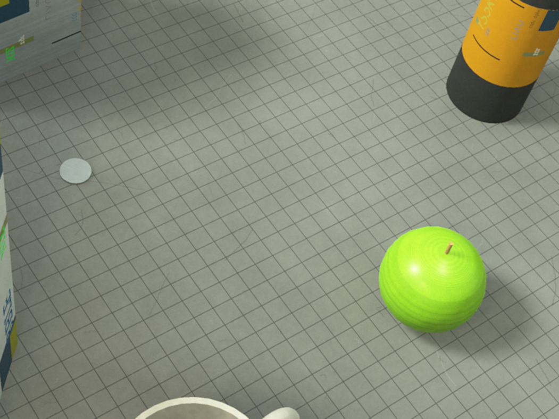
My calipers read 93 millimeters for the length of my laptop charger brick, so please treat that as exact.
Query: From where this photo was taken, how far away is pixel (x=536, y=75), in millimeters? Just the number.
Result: 735
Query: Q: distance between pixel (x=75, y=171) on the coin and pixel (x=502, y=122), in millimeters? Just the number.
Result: 312
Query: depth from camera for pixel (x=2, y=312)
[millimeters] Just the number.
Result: 540
